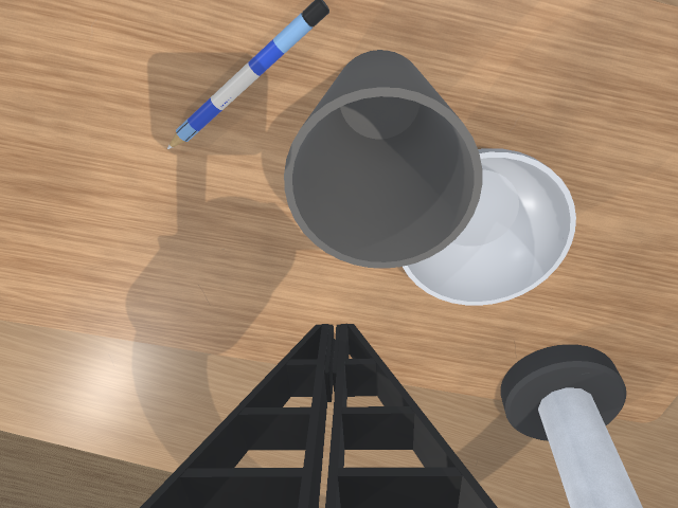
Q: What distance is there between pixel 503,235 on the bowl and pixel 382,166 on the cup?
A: Going straight from pixel 503,235 on the bowl to pixel 382,166 on the cup covers 10.3 cm.
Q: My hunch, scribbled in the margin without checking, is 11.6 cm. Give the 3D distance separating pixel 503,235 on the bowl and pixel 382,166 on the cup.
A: Measured in 3D, the distance from pixel 503,235 on the bowl to pixel 382,166 on the cup is 10.3 cm.
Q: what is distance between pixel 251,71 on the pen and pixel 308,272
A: Taking depth into account, pixel 251,71 on the pen and pixel 308,272 are 13.5 cm apart.
